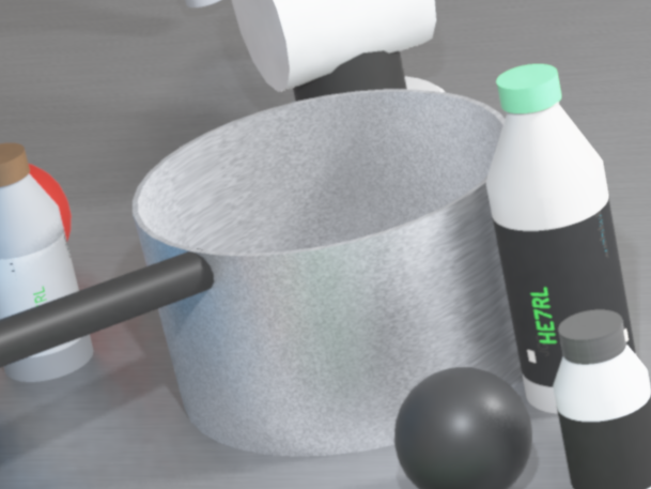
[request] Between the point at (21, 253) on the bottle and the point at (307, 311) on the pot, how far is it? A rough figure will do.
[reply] Somewhere around 0.2 m.
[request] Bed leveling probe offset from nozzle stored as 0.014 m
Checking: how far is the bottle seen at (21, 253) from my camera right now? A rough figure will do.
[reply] About 1.9 m.
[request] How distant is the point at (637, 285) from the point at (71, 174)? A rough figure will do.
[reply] That's roughly 0.4 m.
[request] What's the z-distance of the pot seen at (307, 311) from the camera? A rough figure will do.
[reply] The camera is 1.7 m from the pot seen at (307, 311).
